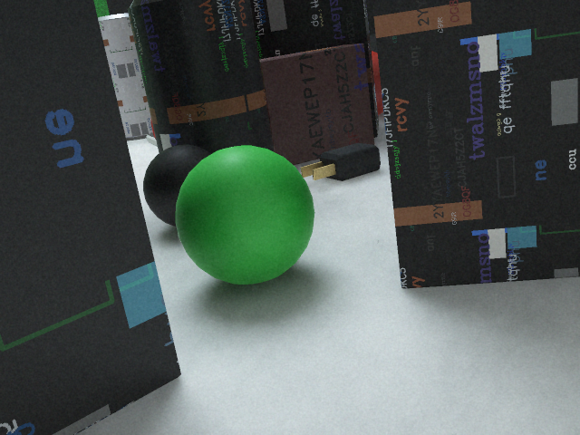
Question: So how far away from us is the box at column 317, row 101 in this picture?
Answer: 411 mm

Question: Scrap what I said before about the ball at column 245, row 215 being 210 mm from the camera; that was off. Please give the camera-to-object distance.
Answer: 197 mm

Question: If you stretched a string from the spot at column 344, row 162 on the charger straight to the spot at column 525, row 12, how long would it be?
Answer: 184 mm

